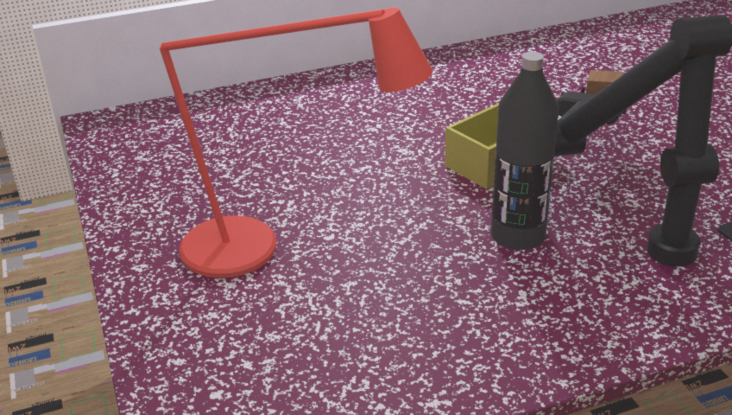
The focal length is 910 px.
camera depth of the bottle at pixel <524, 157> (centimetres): 133.5
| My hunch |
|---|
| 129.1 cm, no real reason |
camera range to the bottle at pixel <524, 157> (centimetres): 133.5
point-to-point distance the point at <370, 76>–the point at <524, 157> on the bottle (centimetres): 69
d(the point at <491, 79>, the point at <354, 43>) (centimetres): 31.2
